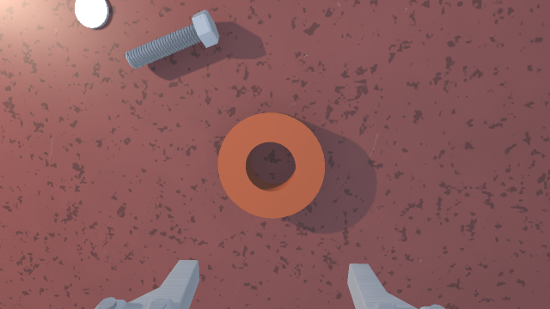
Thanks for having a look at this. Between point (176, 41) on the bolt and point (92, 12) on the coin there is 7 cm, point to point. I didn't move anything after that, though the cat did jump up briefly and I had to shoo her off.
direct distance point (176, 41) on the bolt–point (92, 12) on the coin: 7 cm
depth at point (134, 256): 23.4 cm
